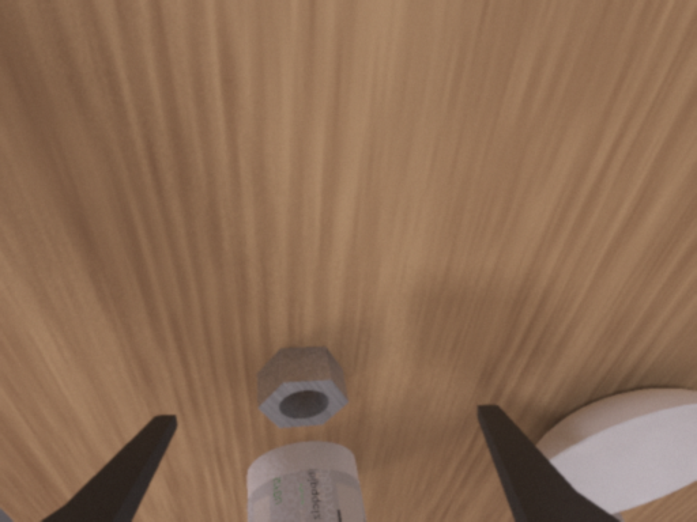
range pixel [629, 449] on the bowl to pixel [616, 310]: 15 cm
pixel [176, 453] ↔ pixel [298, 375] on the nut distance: 9 cm
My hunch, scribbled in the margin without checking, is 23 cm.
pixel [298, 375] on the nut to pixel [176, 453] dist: 9 cm
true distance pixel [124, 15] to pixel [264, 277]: 9 cm
